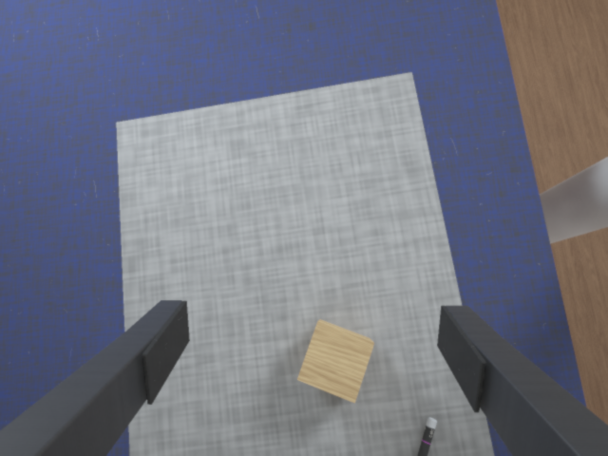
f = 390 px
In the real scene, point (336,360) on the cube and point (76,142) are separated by 43.4cm, point to point.
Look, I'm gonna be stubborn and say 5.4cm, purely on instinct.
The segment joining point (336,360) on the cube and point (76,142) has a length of 43.4cm.
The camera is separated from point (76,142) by 51.7cm.
